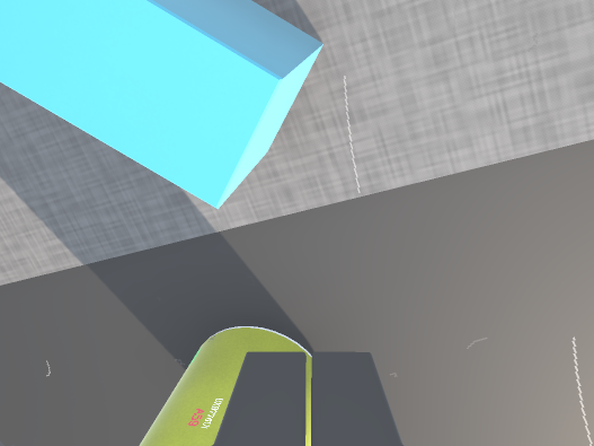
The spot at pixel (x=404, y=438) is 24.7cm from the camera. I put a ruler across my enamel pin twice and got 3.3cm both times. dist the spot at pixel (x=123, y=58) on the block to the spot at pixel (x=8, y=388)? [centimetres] 20.9cm
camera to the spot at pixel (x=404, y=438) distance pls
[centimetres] 24.7cm
